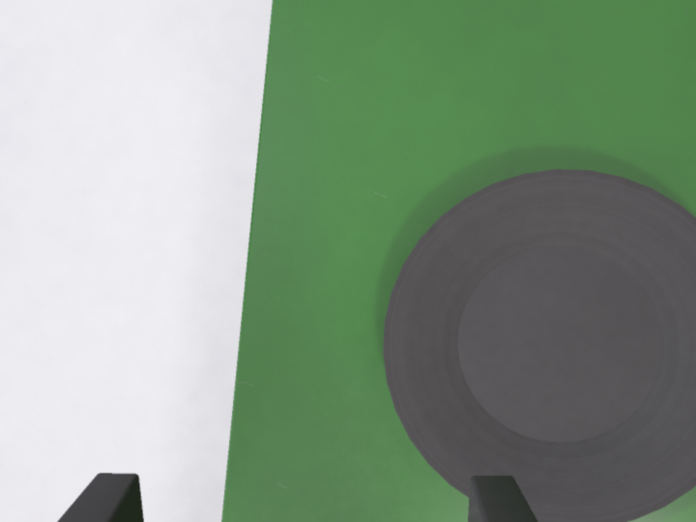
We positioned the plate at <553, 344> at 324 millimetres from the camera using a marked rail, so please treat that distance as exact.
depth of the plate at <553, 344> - 324 millimetres
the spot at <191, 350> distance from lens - 1131 millimetres
